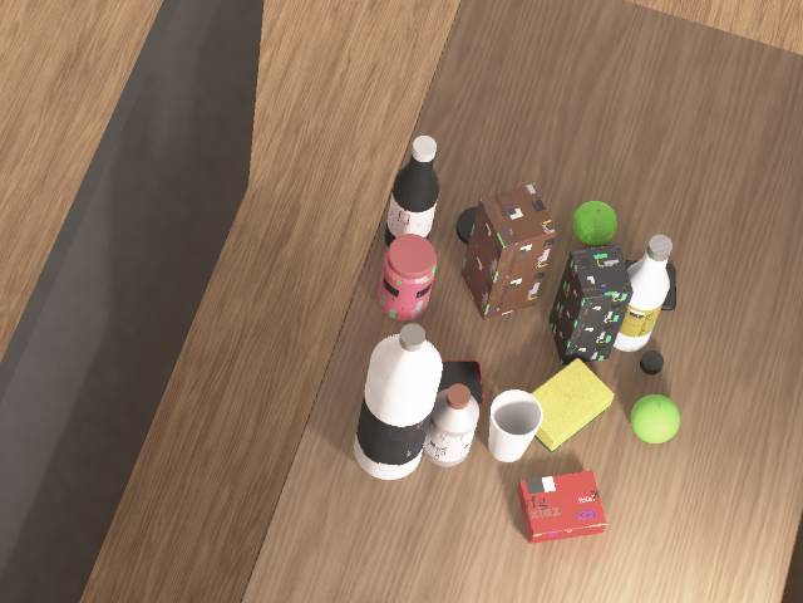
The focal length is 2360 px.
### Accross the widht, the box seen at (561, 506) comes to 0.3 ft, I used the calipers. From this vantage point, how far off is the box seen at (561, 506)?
8.9 ft

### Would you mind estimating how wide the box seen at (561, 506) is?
0.3 ft

